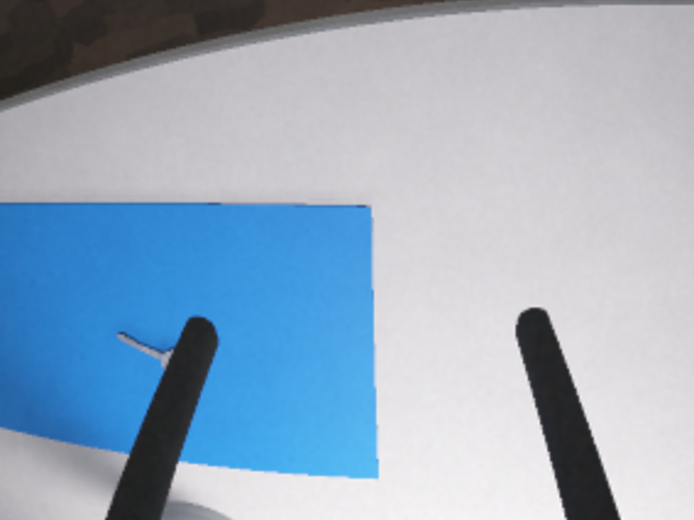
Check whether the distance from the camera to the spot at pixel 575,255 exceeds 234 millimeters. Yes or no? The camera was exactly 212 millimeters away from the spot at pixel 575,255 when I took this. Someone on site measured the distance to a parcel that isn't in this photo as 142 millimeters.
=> no
